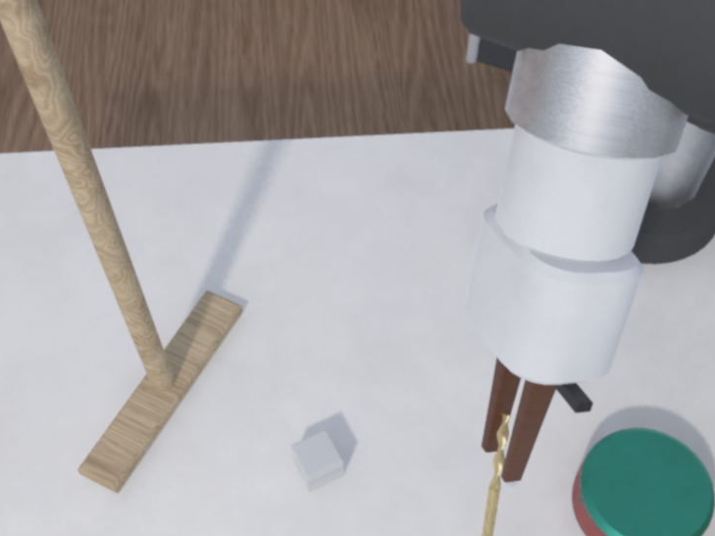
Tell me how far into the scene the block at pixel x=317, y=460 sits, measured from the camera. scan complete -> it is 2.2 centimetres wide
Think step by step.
Real size = 2.2 cm (from the question)
Opposite edges: (297, 470), (337, 450)
Apparent size = √((337 - 297)² + (470 - 450)²) = 45 px
Focal length ≈ 910 px
Distance = focal length × real size / apparent size = 910 × 2.2 / 45 = 44.5 cm
